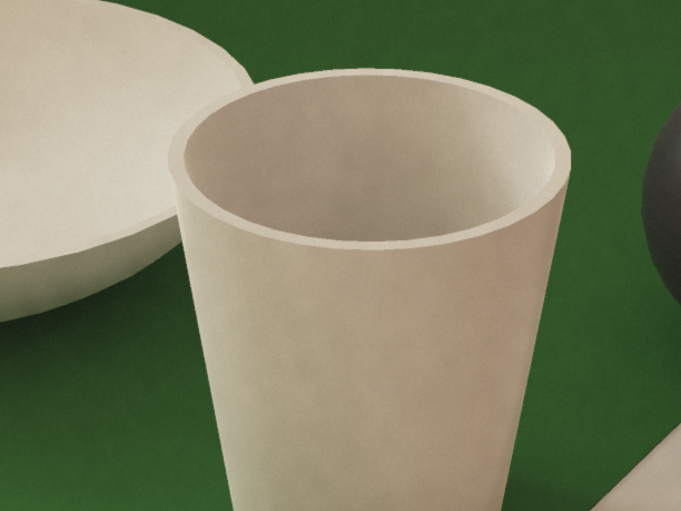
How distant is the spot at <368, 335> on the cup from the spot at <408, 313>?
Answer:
8 millimeters.
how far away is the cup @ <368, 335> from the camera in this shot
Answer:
477 millimeters.
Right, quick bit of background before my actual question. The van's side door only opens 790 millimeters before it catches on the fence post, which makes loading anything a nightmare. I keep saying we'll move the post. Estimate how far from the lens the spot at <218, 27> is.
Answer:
749 millimeters.
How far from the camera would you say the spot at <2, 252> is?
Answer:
626 millimeters.
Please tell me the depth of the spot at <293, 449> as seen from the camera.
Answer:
498 millimeters.
